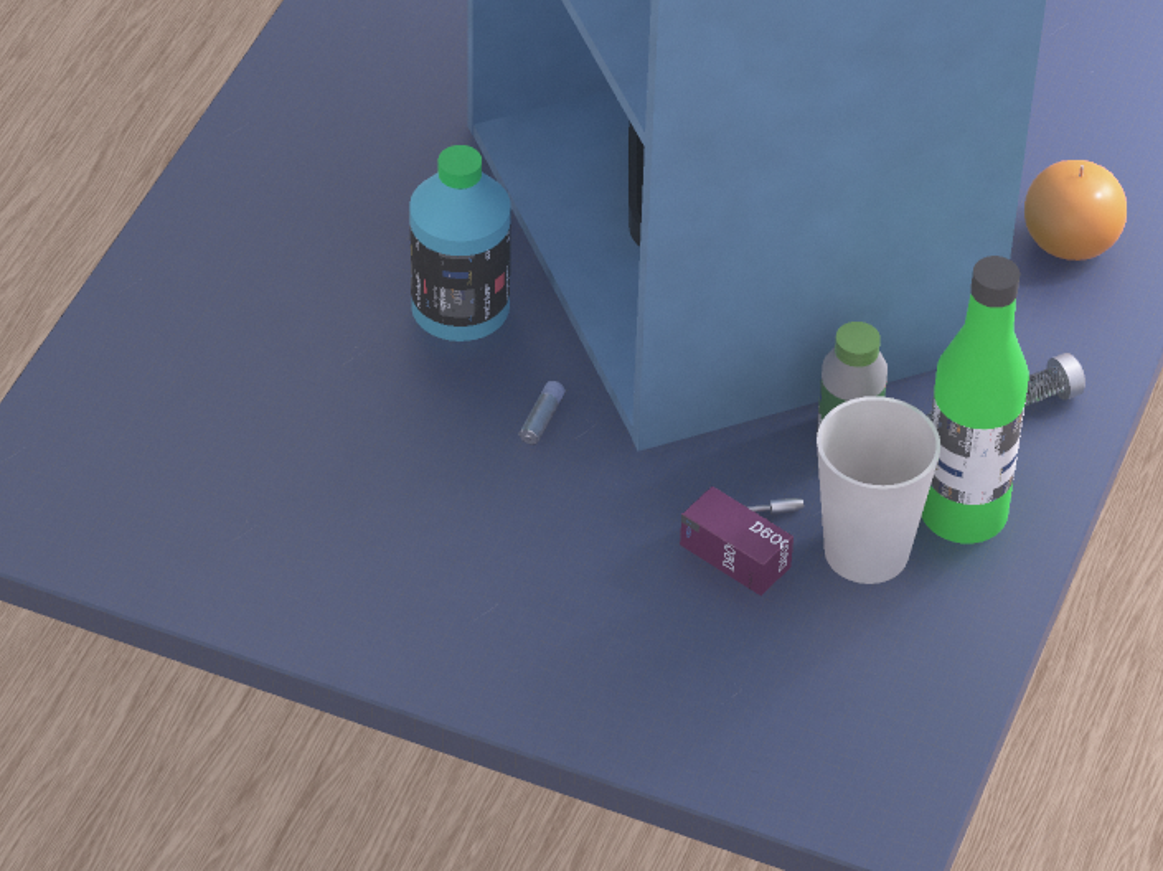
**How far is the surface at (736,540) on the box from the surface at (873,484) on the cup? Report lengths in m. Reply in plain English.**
roughly 0.11 meters

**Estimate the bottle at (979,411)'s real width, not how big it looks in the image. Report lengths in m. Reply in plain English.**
I'd say 0.06 meters.

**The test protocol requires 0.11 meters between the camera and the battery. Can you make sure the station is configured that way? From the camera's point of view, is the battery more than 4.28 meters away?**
no

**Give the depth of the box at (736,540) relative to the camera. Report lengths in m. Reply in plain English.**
That's 2.6 meters.

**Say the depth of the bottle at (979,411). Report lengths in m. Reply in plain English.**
The depth is 2.56 meters.

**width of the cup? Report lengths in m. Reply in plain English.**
0.07 meters, roughly.

